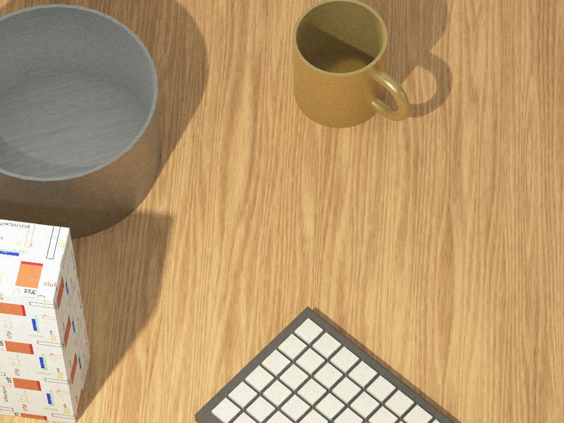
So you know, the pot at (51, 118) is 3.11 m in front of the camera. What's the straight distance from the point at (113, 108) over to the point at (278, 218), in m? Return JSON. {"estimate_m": 0.24}
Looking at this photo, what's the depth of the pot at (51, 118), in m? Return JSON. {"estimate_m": 3.11}
